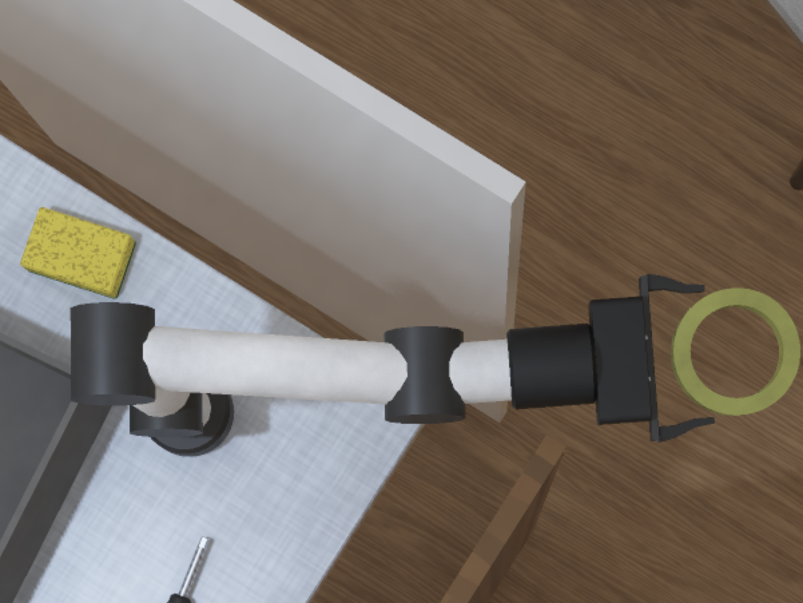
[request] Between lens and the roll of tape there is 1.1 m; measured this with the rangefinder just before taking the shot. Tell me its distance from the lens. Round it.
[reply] 1.1 m.
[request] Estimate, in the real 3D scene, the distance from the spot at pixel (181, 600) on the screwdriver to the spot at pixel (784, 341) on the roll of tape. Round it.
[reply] About 0.5 m.
